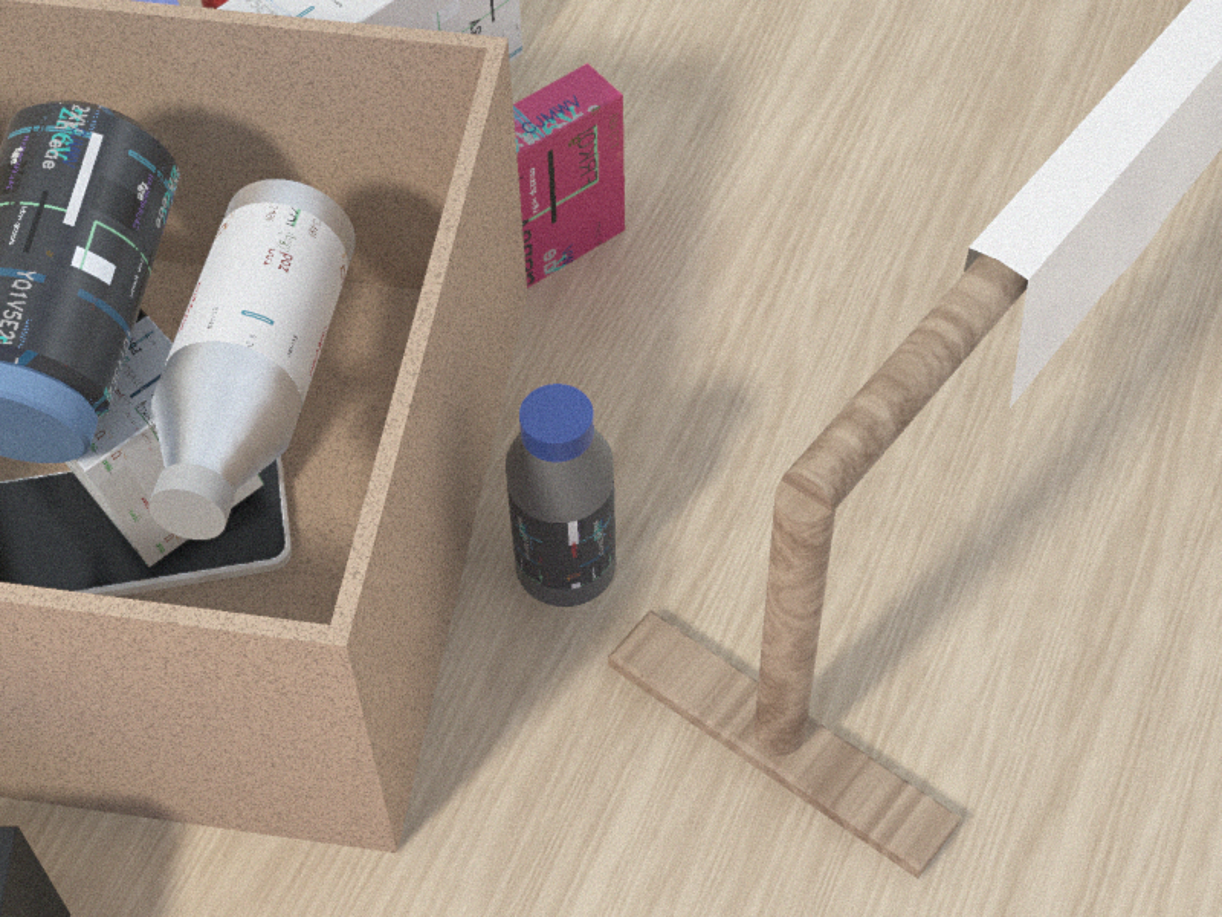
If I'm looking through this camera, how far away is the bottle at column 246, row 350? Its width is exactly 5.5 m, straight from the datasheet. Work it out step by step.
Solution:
5.5 m can't be right, so I'll go by the picture.
Real span ≈ 5.5 cm
Edges: (175, 338), (309, 382)
Apparent span = √((309 - 175)² + (382 - 338)²) = 141 px
Focal length ≈ 2030 px
Depth = focal length × real span / apparent span = 2030 × 5.5 / 141 = 79.2 cm
